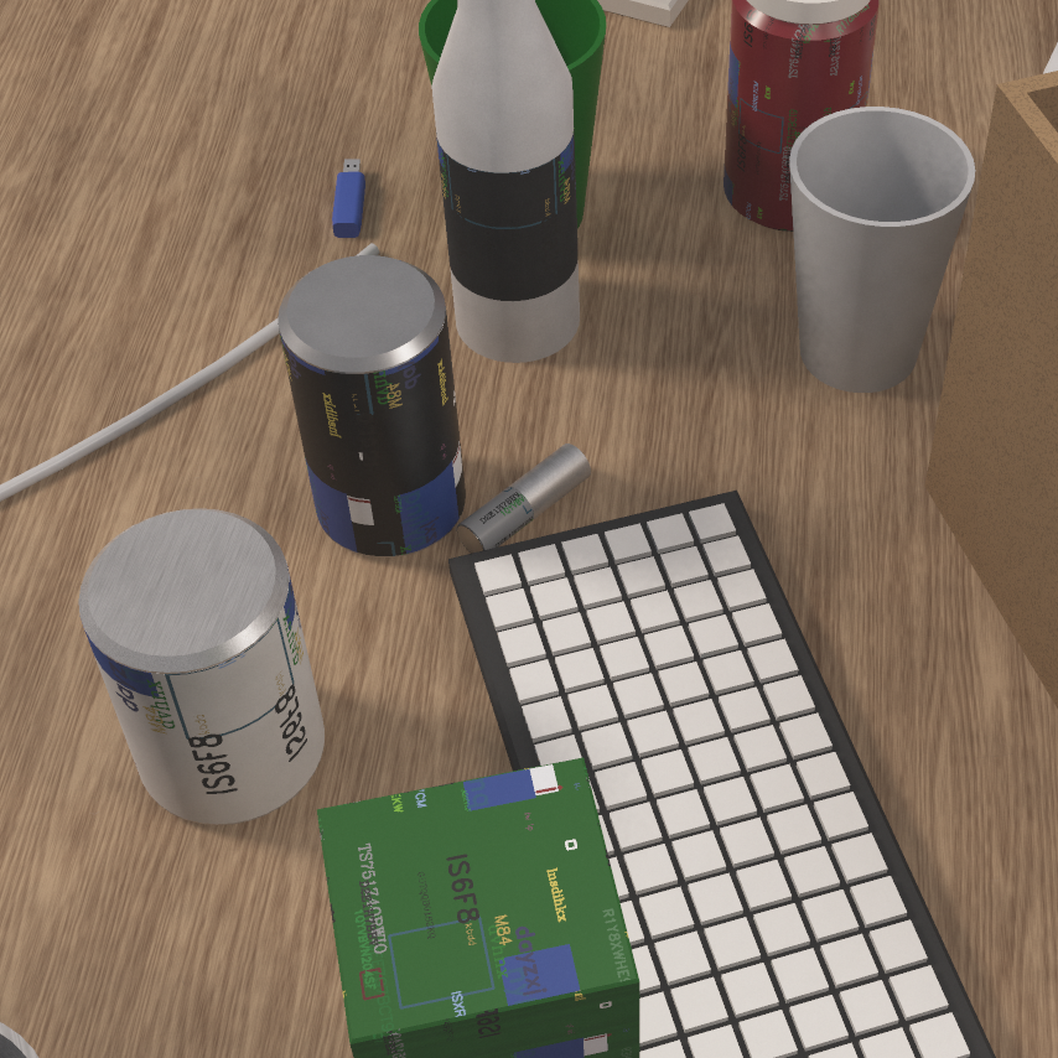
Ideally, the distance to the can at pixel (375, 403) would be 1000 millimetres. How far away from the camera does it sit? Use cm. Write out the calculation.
Real size ≈ 6.4 cm
Opposite edges: (296, 416), (454, 396)
Apparent size = √((454 − 296)² + (416 − 396)²) = 159 px
Focal length ≈ 1890 px
Depth = focal length × real size ÷ apparent size = 1890 × 6.4 ÷ 159 = 76.1 cm
